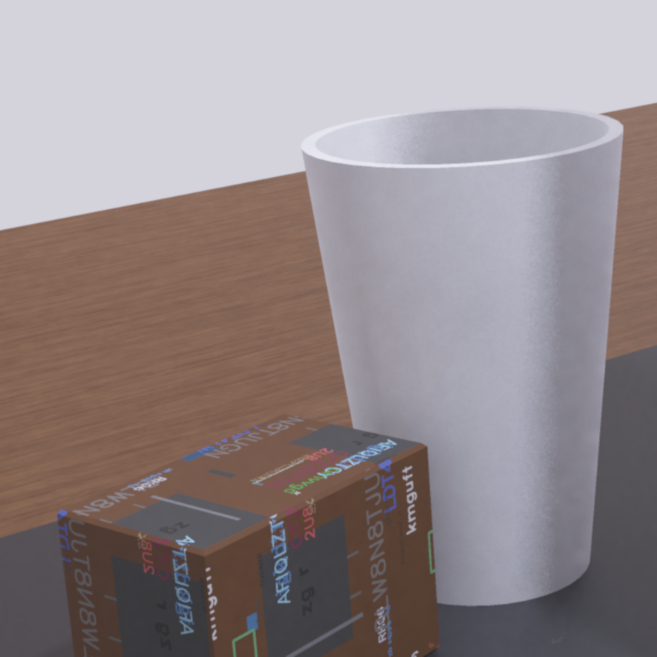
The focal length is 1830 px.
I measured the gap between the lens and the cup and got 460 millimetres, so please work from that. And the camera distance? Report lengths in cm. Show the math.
Depth ≈ 46.0 cm (from the question)
There's nothing to calculate: the depth is 46.0 cm.
